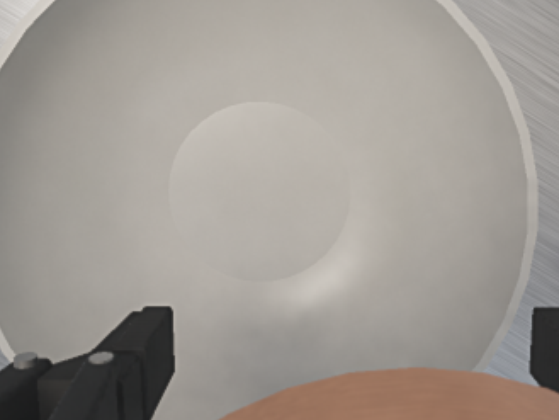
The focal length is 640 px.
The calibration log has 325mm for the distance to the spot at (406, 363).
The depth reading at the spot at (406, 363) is 325mm.
